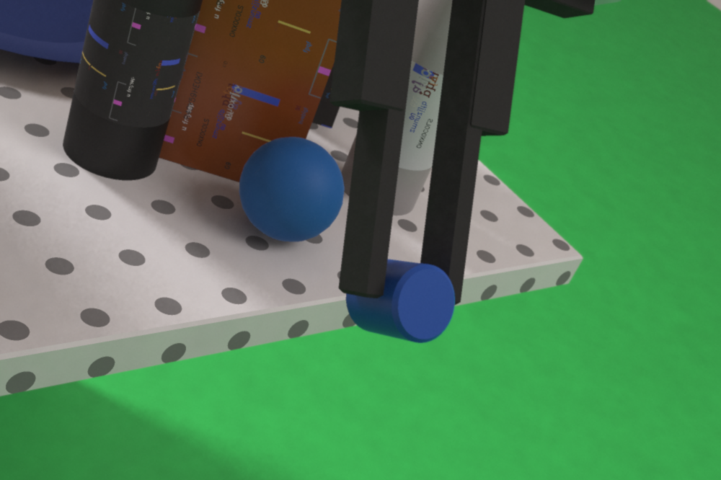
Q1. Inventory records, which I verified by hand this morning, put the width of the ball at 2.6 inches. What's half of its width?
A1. 1.3 inches

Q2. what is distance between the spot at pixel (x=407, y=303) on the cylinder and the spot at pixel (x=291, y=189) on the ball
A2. 13.1 inches

